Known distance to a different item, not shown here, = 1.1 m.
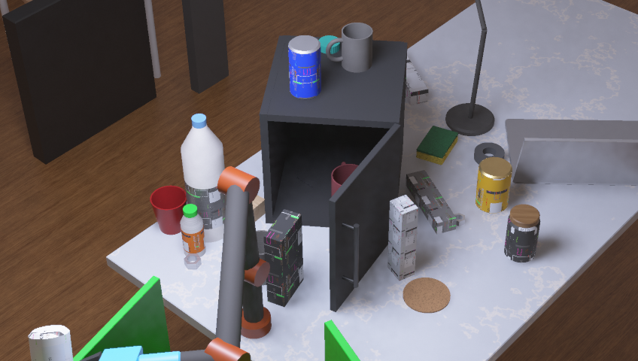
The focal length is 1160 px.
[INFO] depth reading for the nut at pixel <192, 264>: 2.5 m
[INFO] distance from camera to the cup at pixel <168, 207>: 2.6 m
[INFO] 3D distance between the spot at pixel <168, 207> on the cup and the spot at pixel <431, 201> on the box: 0.6 m
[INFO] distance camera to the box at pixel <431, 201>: 2.6 m
